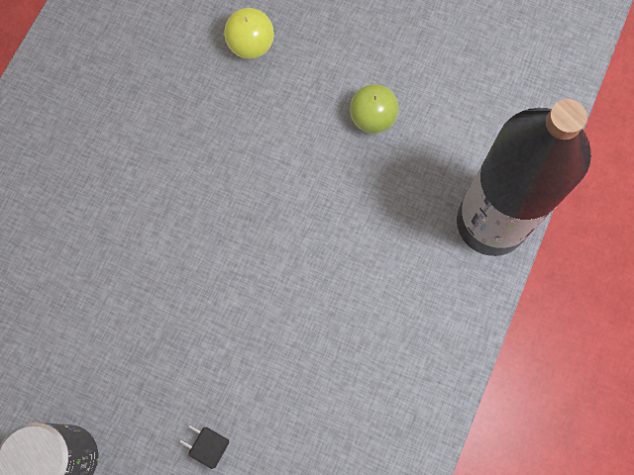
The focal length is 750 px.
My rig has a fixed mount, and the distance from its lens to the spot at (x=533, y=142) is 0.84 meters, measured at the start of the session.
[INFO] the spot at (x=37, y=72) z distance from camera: 1.265 meters.
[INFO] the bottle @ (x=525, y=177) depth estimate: 0.868 meters.
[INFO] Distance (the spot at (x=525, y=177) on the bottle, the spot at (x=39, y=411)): 0.774 meters.
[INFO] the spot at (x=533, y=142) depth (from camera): 0.84 meters.
